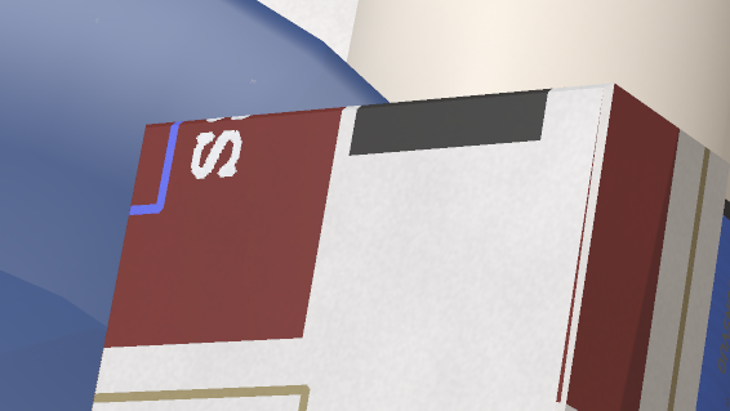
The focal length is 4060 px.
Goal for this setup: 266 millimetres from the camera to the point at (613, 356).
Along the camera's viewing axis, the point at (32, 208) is 538 millimetres out.
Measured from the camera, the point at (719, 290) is 530 millimetres away.
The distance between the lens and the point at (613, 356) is 452 millimetres.
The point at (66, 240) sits 535 millimetres from the camera.
